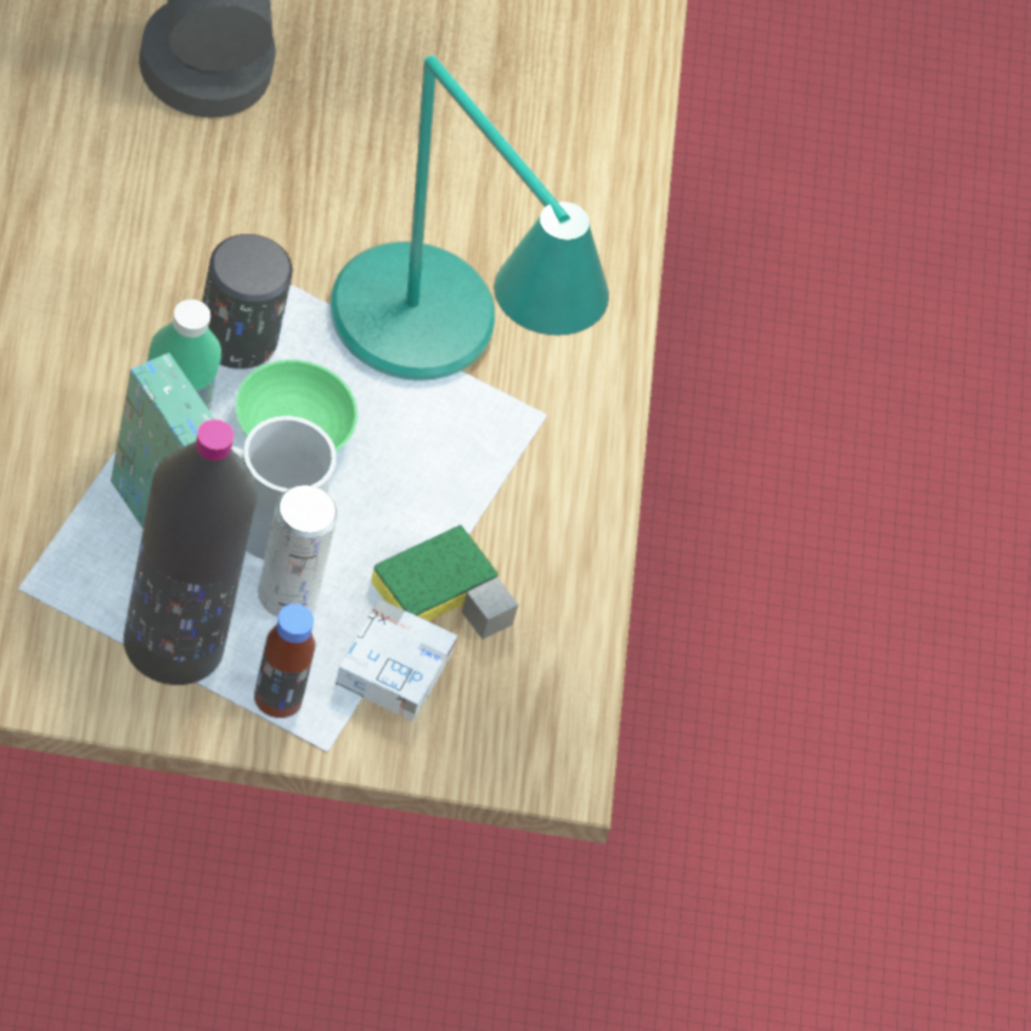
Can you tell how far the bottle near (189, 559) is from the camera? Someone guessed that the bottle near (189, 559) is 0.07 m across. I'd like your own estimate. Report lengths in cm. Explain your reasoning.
Physical size ≈ 8.6 cm
Endpoints: (141, 541), (242, 562)
Apparent size = sqrt((242 - 141)^2 + (562 - 541)^2) = 103 px
Focal length ≈ 5970 px
Depth = focal length * physical size / apparent size = 5970 * 8.6 / 103 = 498.5 cm
